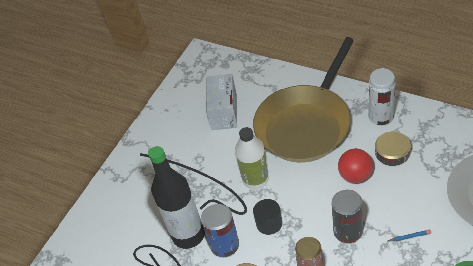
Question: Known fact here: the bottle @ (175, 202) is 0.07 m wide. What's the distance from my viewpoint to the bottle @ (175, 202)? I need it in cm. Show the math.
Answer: Physical span = 7.0 cm (as stated)
Endpoints: (156, 203), (190, 190)
Apparent span = sqrt((190 - 156)^2 + (203 - 190)^2) = 36 px
Focal length: about 700 px
Depth = focal length * physical span / apparent span = 700 * 7.0 / 36 = 136.1 cm
